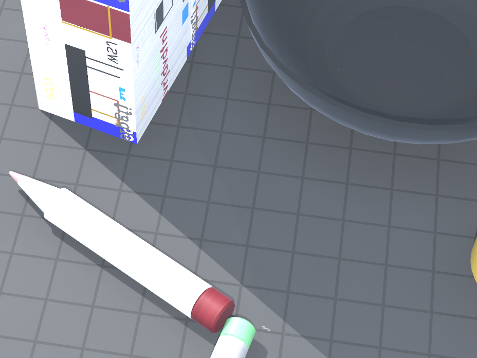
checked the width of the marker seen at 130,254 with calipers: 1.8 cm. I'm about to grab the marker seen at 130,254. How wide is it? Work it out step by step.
True size = 1.8 cm, as given
Answer: 1.8 cm
